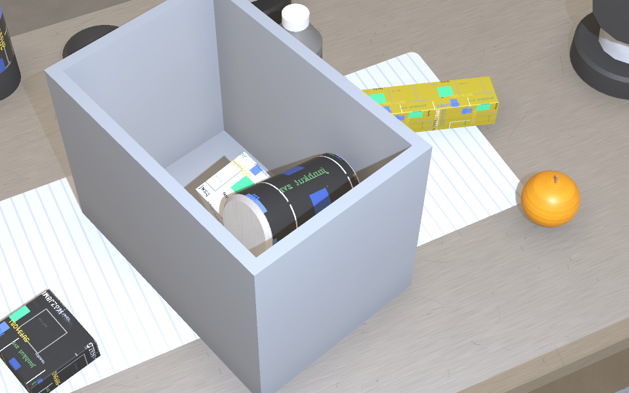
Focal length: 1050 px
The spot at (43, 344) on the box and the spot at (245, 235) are 23 cm apart.
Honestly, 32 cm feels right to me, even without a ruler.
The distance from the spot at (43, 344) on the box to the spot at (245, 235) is 23 cm.
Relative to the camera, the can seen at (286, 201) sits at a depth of 93 cm.
